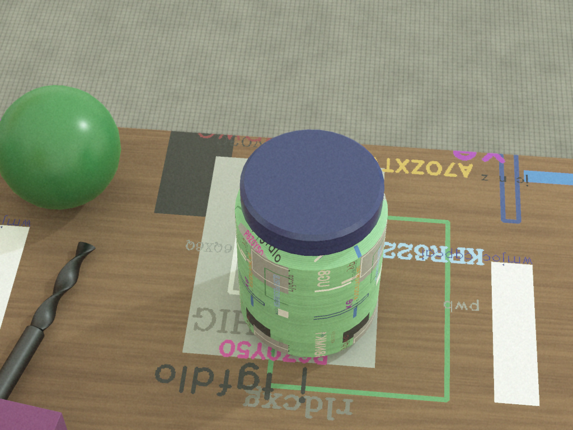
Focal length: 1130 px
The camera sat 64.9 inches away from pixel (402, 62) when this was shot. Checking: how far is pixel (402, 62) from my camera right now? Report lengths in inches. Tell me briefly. It's 64.9 inches.
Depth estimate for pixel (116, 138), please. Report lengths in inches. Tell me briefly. The camera is 19.3 inches from pixel (116, 138).
